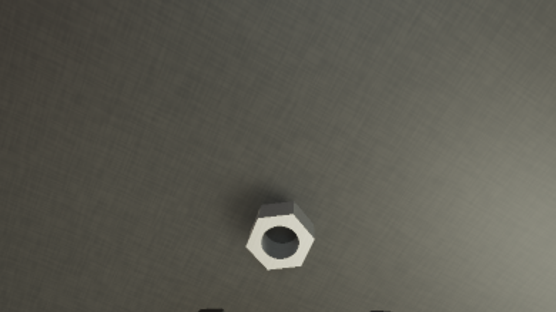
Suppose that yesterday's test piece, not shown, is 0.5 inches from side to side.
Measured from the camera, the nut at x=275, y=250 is 8.9 inches away.
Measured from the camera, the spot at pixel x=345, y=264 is 9.3 inches away.
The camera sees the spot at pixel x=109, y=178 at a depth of 9 inches.
